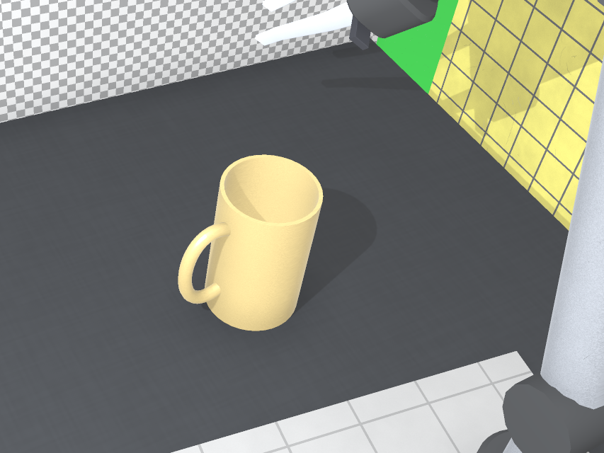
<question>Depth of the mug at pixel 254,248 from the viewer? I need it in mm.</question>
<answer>682 mm</answer>
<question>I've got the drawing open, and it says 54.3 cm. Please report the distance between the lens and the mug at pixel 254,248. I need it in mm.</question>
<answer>543 mm</answer>
